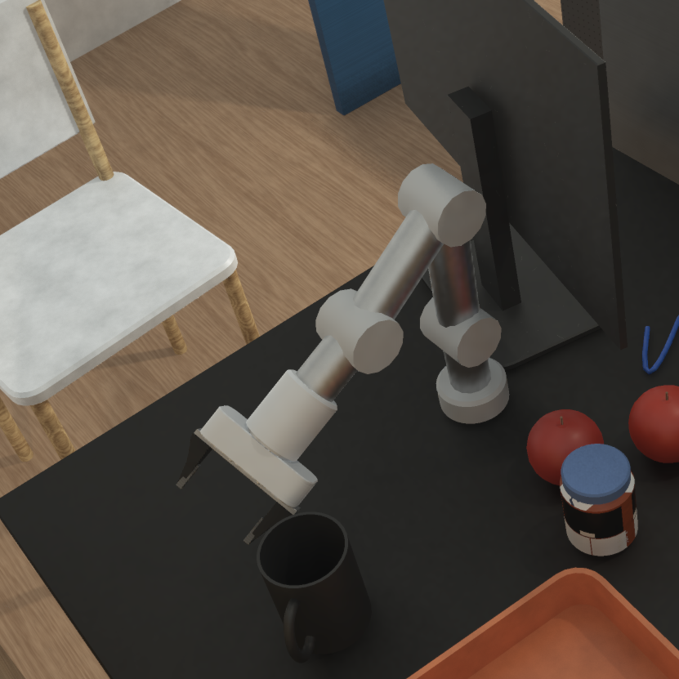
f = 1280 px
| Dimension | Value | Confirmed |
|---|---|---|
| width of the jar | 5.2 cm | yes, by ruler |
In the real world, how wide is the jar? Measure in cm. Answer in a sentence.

Edge to edge, the jar spans 5.2 cm.

